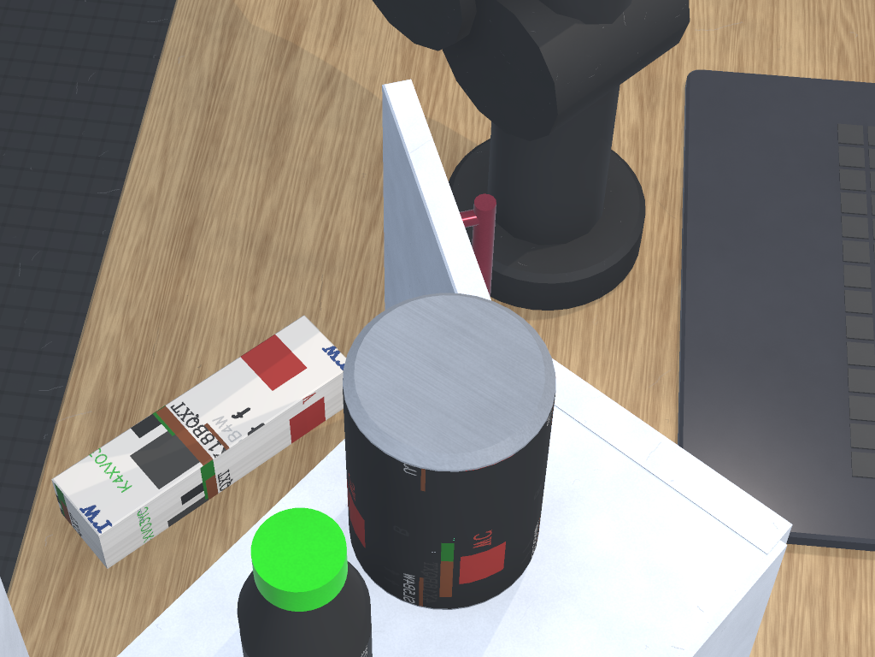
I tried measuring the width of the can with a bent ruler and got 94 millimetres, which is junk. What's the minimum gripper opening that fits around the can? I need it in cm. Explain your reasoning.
Depth ≈ 66.6 cm
Opposite edges: (345, 451), (548, 451)
Apparent span = 548 - 345 = 203 px
Focal length ≈ 1890 px
True span = depth × apparent span / focal length = 66.6 × 203 / 1890 = 7.2 cm
